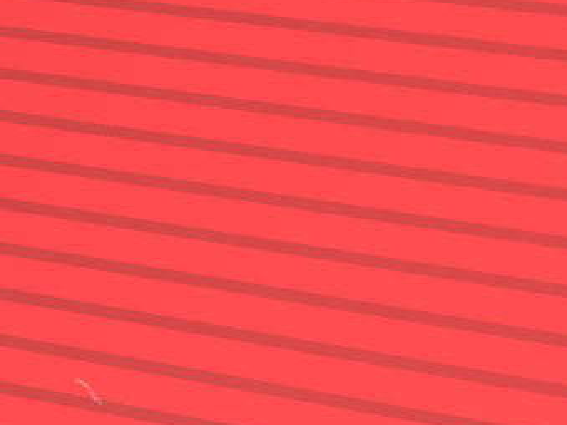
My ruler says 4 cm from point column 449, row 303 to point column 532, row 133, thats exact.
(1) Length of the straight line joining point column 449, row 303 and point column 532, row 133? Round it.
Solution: It's 4 cm, as stated.
